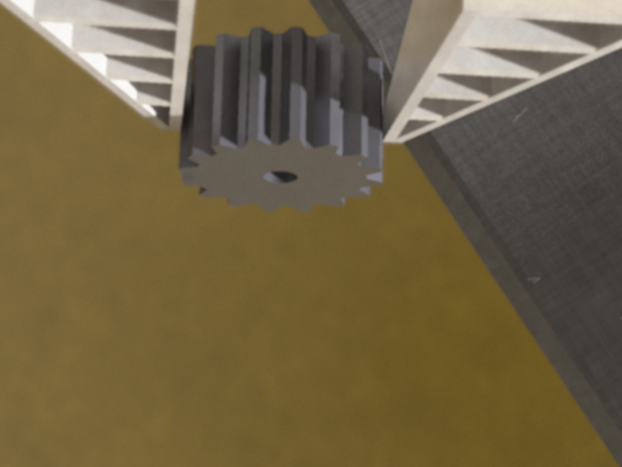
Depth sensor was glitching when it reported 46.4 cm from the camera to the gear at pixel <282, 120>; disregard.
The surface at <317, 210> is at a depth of 141.6 cm.
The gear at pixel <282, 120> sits 29.8 cm from the camera.
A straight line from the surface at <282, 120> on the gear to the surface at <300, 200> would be 2.8 cm long.
